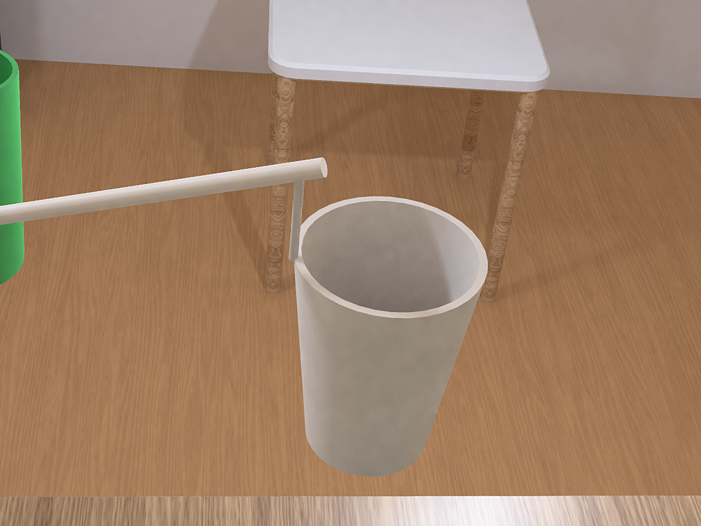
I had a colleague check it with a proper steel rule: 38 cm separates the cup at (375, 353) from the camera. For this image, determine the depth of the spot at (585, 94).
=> 243.5 cm.
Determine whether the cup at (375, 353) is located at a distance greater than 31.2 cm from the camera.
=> Yes.
